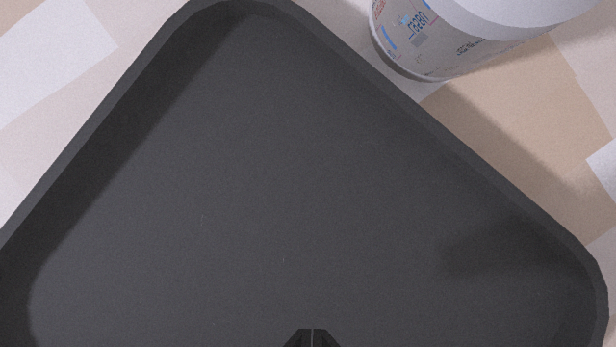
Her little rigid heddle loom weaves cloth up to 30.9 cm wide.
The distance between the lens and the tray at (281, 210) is 20.9 cm.
